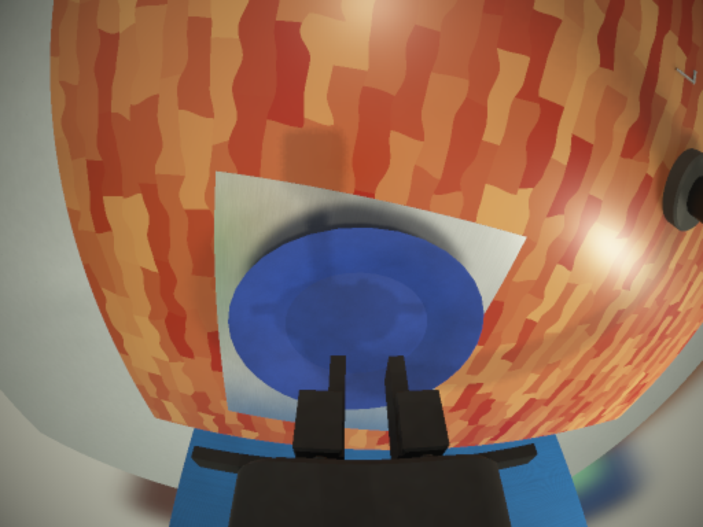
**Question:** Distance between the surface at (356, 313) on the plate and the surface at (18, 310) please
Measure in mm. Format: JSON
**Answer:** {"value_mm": 2575}

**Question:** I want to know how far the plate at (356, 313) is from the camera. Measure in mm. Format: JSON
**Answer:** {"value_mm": 273}

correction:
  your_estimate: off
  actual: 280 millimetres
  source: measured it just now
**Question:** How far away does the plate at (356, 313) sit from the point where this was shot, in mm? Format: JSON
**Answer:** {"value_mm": 280}

